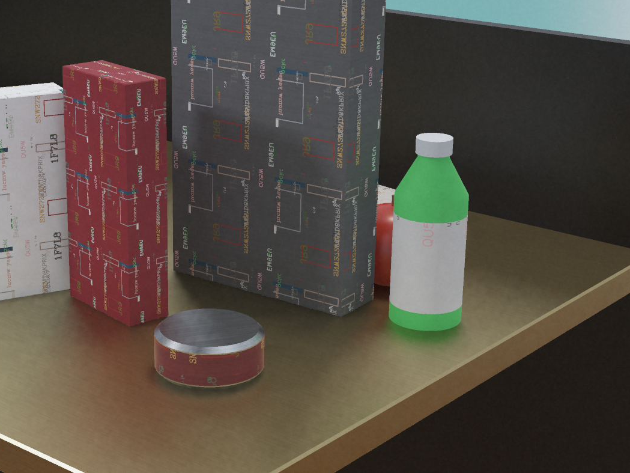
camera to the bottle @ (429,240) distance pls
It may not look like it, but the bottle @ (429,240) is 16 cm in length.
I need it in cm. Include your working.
True span ≈ 16.0 cm (as stated)
Edge pixels: (423, 330), (435, 133)
Apparent span = sqrt((435 - 423)^2 + (330 - 133)^2) = 197 px
Focal length ≈ 1360 px
Distance = focal length * true span / apparent span = 1360 * 16.0 / 197 = 110.5 cm
